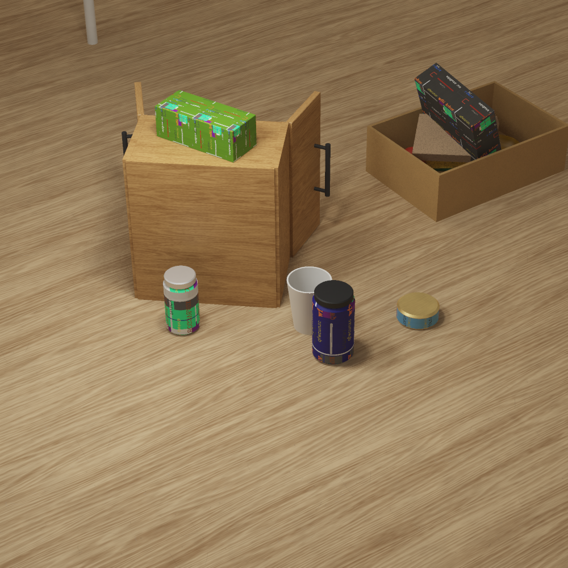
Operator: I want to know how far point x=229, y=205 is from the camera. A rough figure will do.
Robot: Approx. 2.7 m
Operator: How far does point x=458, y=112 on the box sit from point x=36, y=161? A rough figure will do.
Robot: Approx. 1 m
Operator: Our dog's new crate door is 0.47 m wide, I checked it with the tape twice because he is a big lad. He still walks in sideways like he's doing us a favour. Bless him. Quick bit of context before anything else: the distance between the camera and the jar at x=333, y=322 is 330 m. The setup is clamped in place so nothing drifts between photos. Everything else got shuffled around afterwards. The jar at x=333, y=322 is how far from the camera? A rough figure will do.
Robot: It looks closer to 2.6 m, so I'd double-check that 330 m.
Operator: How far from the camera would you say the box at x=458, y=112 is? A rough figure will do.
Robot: Approx. 3 m
